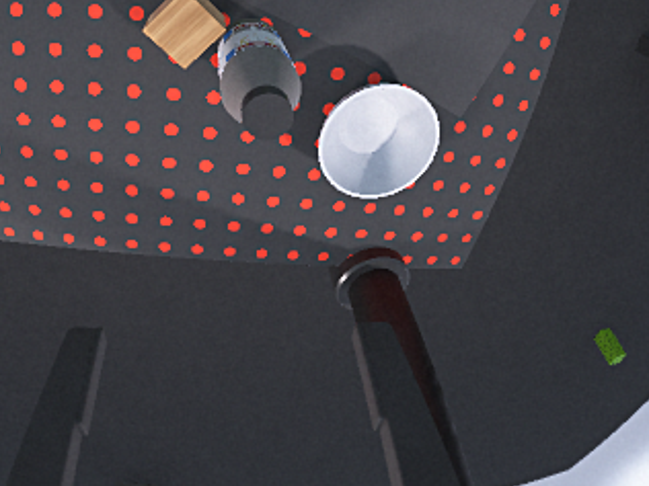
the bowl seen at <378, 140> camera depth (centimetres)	44
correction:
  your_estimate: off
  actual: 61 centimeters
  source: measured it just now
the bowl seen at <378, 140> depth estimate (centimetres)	61
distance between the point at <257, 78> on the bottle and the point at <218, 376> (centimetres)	271.7
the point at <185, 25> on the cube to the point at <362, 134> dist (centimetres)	27
